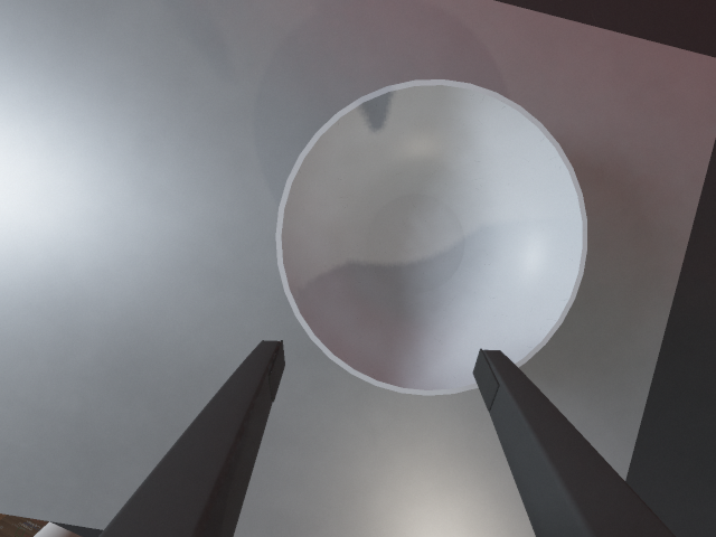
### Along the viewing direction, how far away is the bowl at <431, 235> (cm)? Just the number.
21

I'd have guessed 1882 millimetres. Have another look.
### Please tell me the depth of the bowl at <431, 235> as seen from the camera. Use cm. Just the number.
21

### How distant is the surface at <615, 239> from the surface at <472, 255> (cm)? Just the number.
10.8

